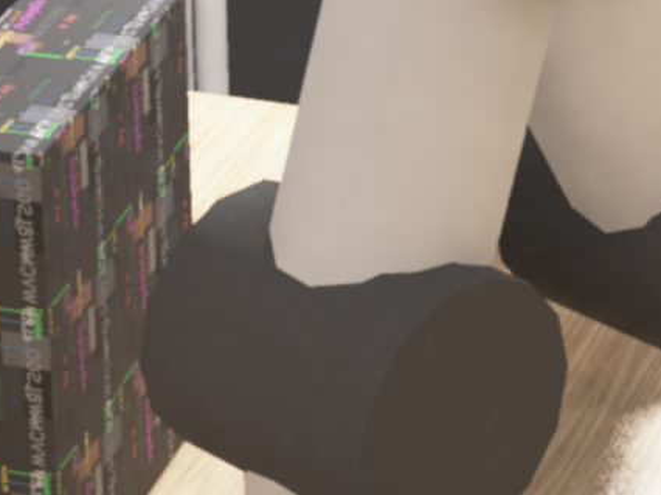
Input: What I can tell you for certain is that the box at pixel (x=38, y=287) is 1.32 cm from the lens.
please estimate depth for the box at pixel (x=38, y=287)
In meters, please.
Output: I think there's been a mix-up: it looks like 1.32 m, not 1.32 cm.
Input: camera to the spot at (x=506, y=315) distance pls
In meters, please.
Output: 1.27 m
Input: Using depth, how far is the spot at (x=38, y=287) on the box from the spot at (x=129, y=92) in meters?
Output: 0.1 m
